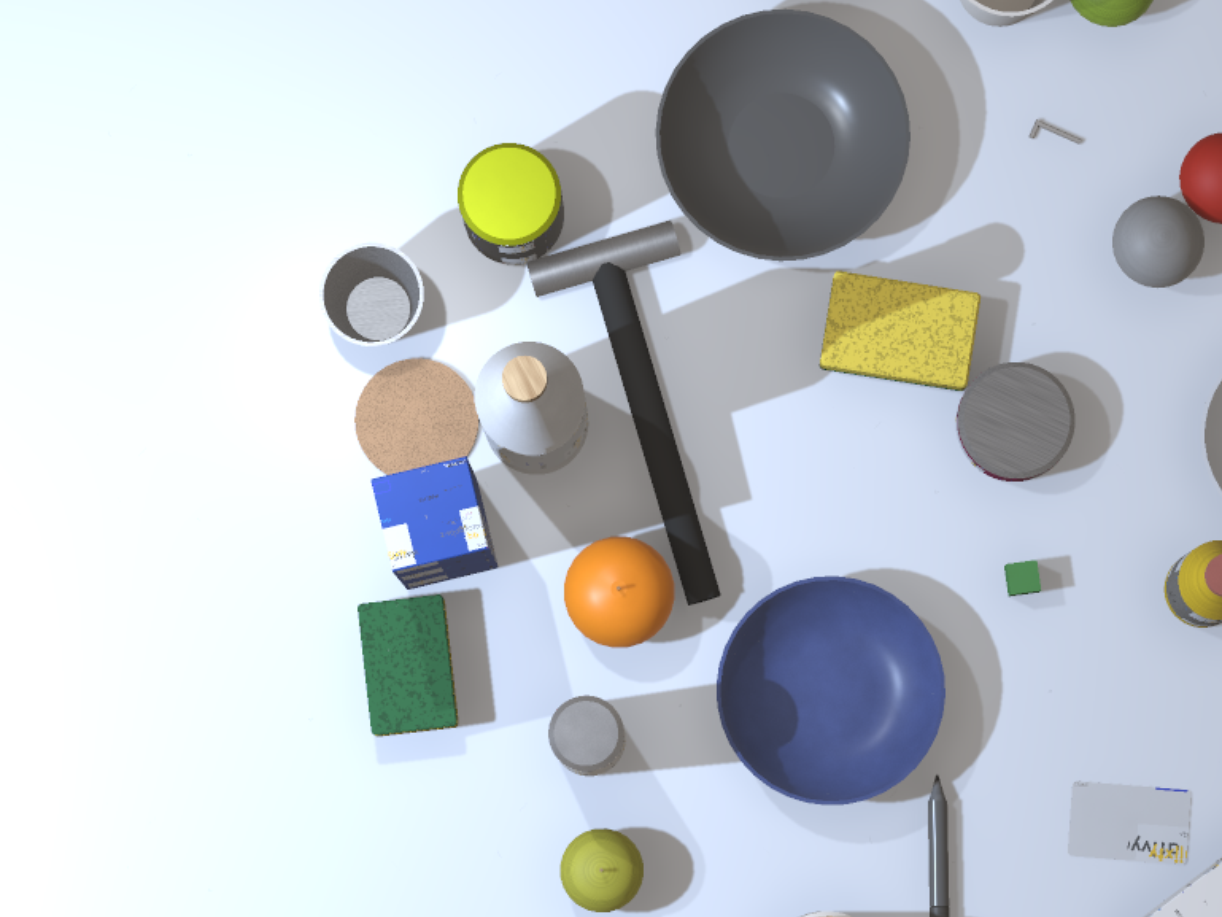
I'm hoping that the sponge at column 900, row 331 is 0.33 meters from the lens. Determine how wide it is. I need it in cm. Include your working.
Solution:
Distance from the camera: about 344.0 cm
Opposite edges: (892, 380), (908, 281)
Size in pixels = sqrt((908 - 892)^2 + (380 - 281)^2) = 100 px
Focal length: about 4740 px
Physical size = distance from the camera * size in pixels / focal length = 344.0 * 100 / 4740 = 7.3 cm
